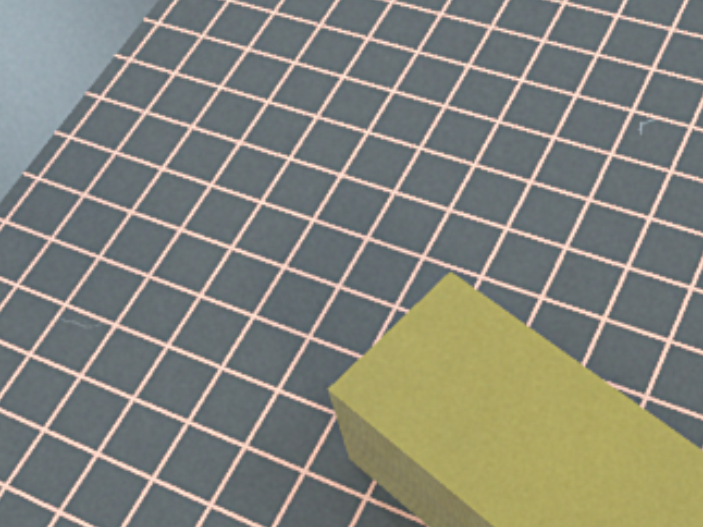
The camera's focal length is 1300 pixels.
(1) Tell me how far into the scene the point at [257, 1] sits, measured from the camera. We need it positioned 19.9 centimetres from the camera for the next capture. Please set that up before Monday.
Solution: 33.4 centimetres
